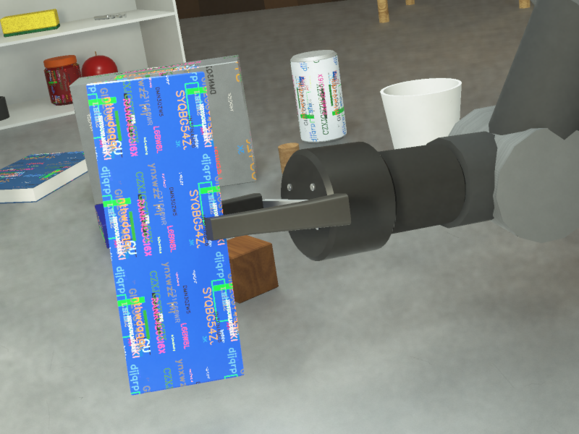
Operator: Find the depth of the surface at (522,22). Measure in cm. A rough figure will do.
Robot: 210
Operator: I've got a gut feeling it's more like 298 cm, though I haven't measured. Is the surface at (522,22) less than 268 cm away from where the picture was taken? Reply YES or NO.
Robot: YES
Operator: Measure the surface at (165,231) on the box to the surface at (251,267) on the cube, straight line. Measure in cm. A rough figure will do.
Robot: 24
